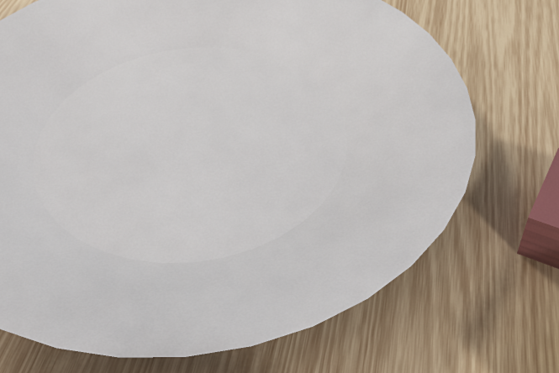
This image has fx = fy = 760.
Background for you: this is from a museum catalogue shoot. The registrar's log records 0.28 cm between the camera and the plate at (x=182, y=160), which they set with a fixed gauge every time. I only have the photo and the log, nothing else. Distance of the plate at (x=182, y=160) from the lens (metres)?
That 0.28 cm doesn't fit this picture. I'd estimate 0.28 m.

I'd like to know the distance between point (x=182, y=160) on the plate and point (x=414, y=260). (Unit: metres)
0.098 m

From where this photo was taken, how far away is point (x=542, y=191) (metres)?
0.245 m

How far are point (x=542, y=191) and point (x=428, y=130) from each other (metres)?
0.046 m

